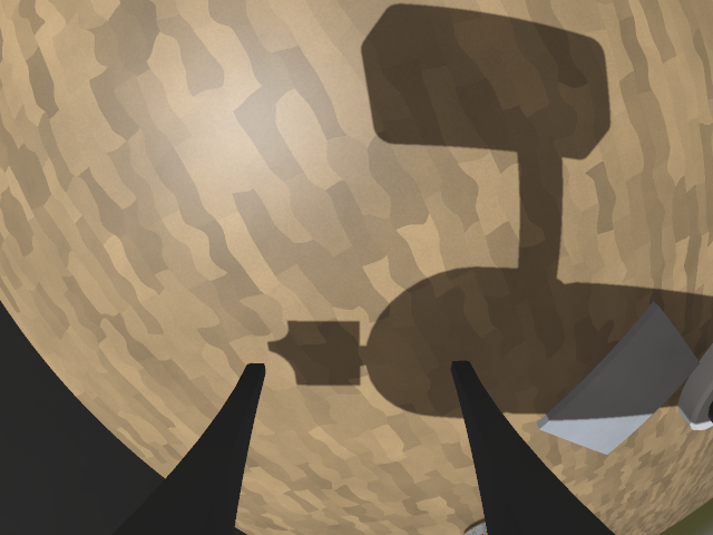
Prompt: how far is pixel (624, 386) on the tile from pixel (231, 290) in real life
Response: 191 mm

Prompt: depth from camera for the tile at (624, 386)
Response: 142 mm

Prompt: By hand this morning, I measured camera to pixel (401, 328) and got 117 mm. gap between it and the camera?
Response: 117 mm

